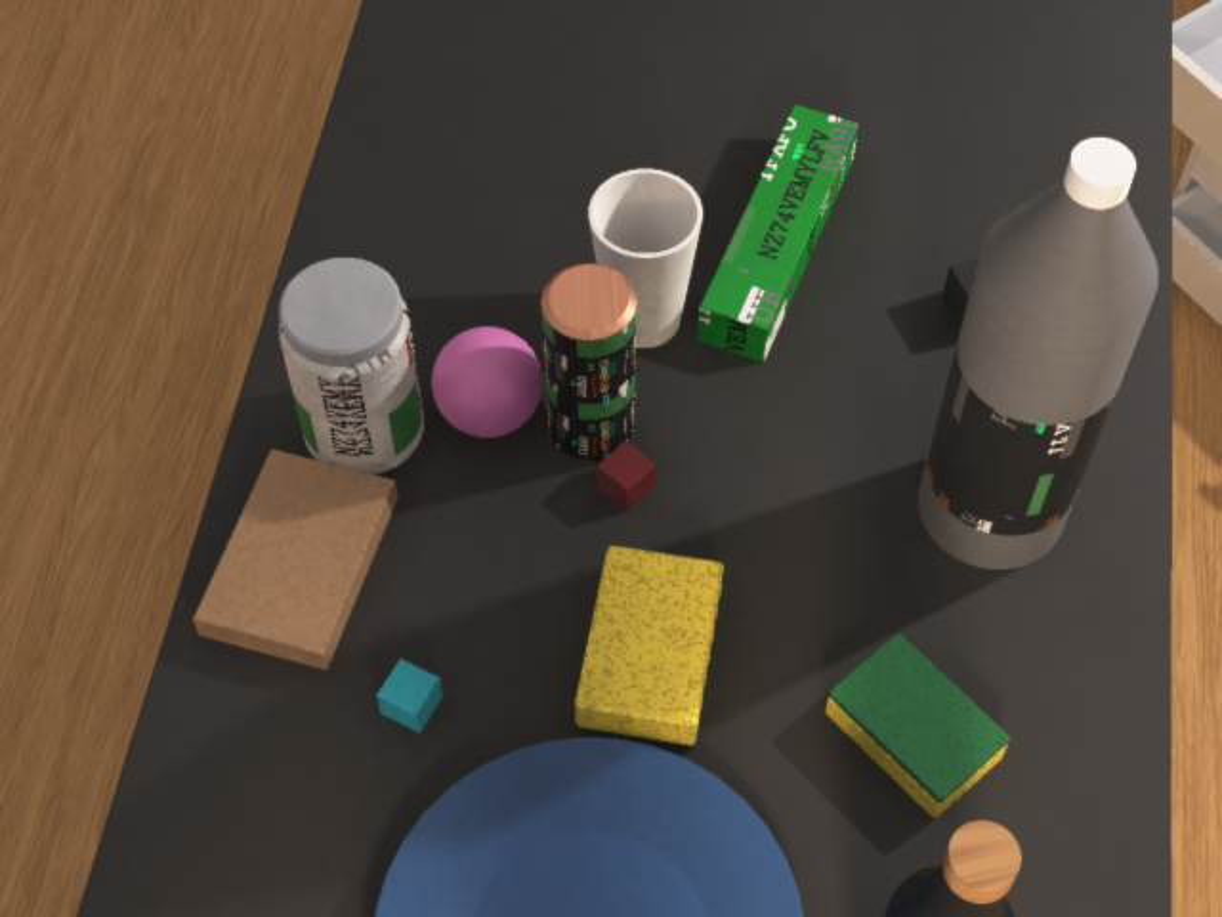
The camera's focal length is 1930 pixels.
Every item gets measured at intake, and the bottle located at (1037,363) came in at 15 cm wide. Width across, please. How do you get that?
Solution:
Physical span = 15.0 cm (your figure)
So the width is 15.0 cm.
